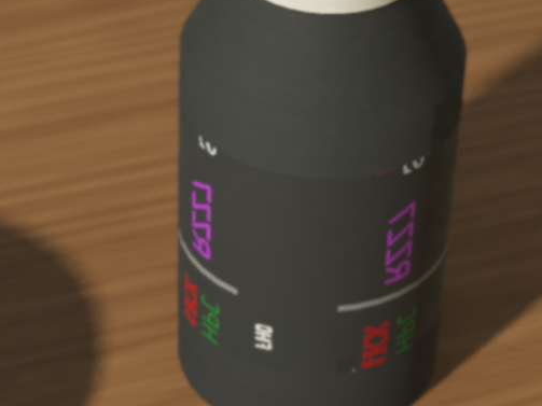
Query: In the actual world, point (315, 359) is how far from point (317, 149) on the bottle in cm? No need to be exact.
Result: 4 cm
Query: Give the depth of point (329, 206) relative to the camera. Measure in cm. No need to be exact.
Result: 36 cm
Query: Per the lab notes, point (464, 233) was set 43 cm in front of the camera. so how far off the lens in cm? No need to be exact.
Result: 43 cm
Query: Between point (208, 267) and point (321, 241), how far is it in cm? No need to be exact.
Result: 2 cm
